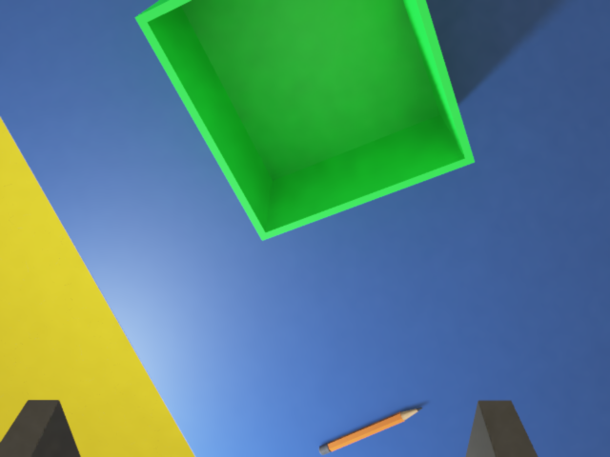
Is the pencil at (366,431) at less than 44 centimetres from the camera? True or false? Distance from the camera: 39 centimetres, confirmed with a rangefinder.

True

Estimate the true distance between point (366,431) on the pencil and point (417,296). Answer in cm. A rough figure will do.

Straight line: 12 centimetres.

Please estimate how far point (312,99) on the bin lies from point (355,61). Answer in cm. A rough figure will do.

Straight line: 3 centimetres.

